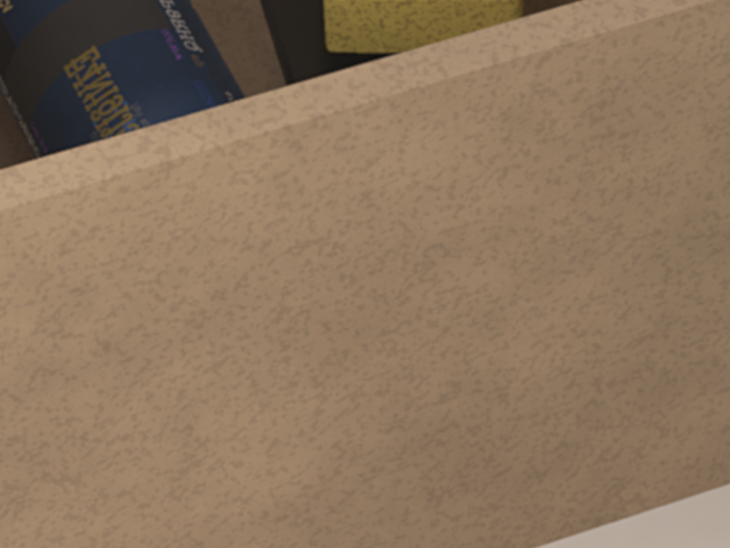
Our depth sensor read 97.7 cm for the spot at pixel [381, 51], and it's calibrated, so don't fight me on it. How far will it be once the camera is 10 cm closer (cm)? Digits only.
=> 87.7
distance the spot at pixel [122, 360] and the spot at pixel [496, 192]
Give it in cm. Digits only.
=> 7.7
